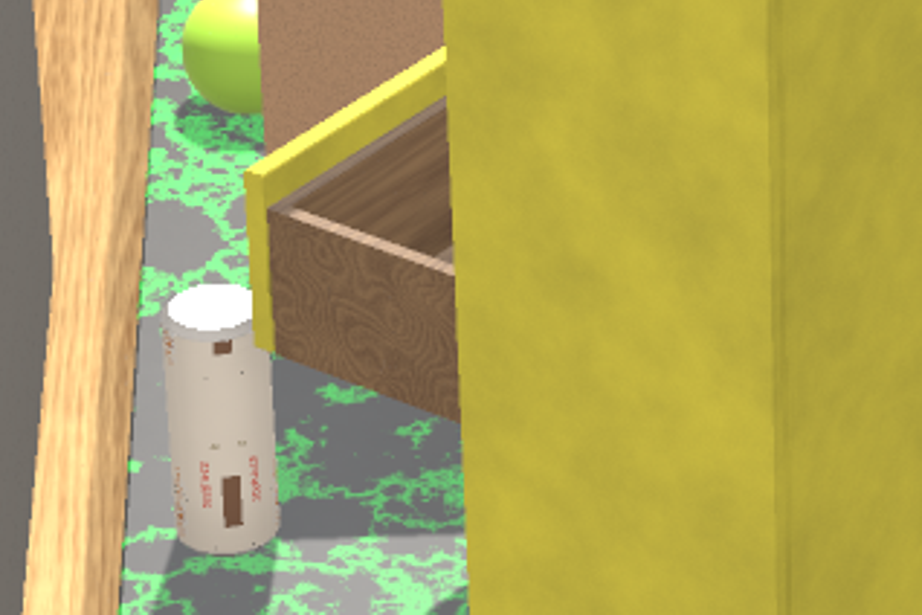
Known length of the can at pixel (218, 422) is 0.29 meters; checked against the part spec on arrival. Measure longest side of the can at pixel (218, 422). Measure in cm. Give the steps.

True span = 29.0 cm, as given
There's nothing to calculate: the length is 29.0 cm.
